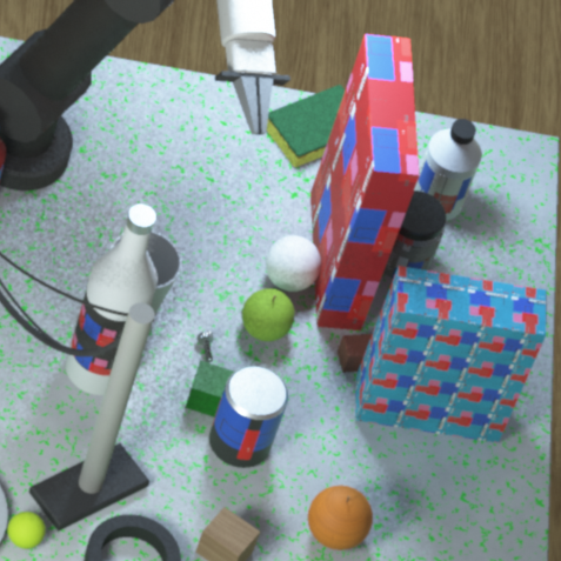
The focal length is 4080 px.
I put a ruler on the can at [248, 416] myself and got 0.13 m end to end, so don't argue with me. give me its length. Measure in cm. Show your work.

Actual size ≈ 13.0 cm (as stated)
Answer: 13.0 cm
